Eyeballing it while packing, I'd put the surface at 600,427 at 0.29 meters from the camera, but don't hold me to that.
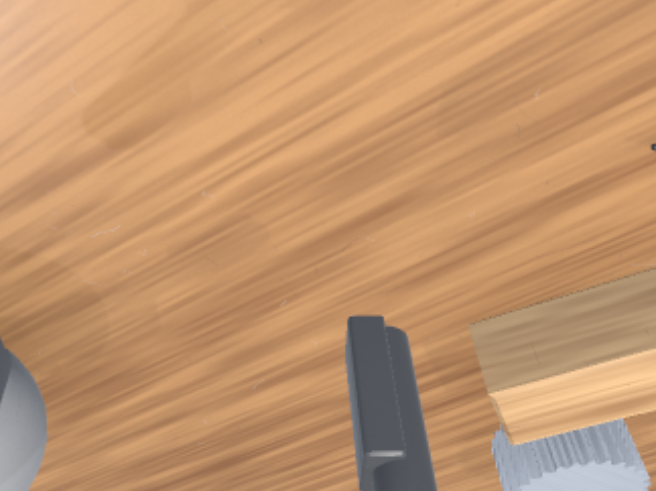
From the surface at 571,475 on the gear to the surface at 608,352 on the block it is 0.061 meters.
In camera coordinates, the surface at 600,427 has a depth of 0.231 meters.
